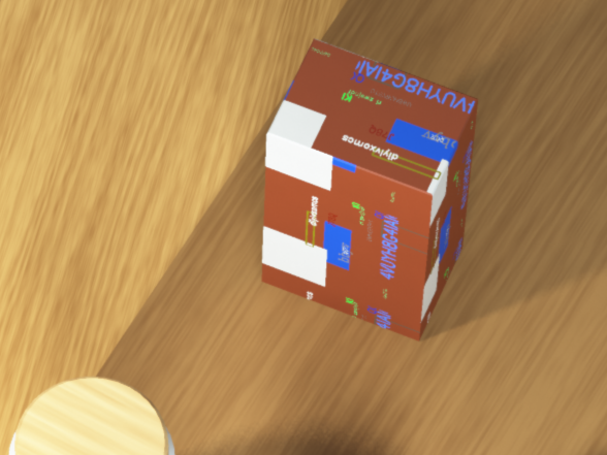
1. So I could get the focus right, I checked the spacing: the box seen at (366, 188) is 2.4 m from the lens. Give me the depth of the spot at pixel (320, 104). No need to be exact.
2.4 m
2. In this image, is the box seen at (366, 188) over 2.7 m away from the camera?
no
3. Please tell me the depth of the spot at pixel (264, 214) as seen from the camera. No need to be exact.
2.5 m
